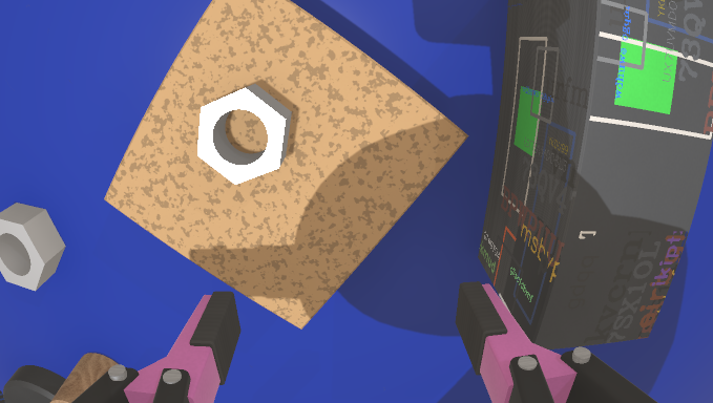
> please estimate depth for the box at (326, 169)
13.7 centimeters
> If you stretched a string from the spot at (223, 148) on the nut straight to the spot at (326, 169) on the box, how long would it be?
3.4 centimeters
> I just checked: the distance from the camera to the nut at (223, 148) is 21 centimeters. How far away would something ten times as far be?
210 centimeters
